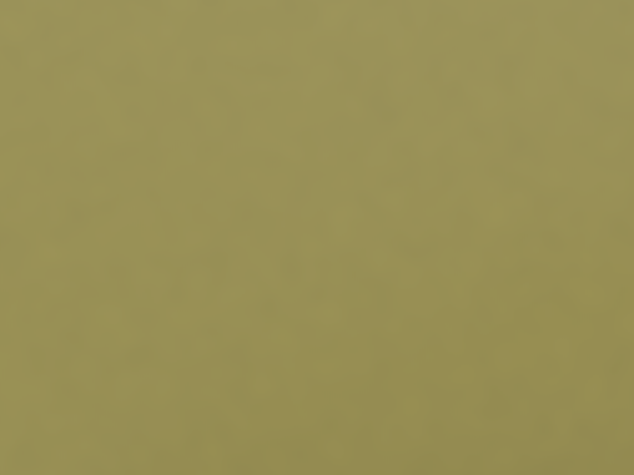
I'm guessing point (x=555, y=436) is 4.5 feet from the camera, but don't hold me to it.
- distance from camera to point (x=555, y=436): 5.1 feet
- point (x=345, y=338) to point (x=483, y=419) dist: 0.3 feet
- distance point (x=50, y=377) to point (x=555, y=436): 0.9 feet
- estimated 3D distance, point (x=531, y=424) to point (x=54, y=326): 0.9 feet
